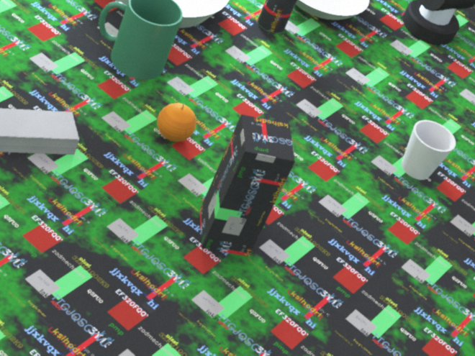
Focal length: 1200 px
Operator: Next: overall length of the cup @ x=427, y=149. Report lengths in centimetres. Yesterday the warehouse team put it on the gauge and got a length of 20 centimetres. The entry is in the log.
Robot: 20 centimetres
